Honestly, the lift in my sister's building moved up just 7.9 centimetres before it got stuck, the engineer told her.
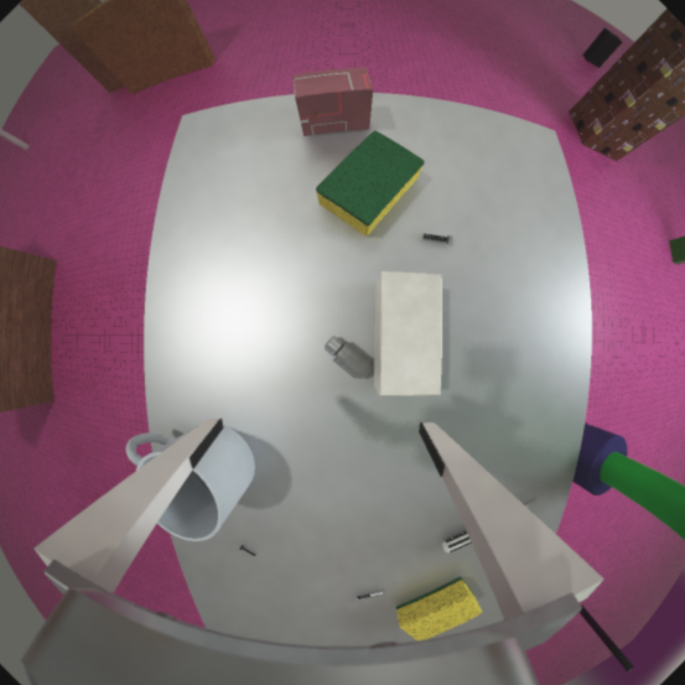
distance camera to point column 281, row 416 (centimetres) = 27.9
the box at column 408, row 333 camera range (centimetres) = 22.3
